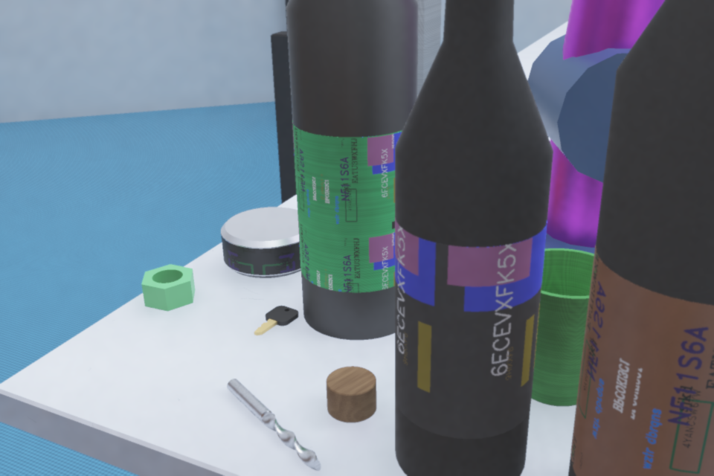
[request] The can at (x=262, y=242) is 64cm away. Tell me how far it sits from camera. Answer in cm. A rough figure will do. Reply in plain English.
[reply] It's 64cm, as stated.
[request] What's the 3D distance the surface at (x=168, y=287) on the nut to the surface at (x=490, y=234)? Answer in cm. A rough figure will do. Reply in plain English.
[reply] It comes to 33cm.
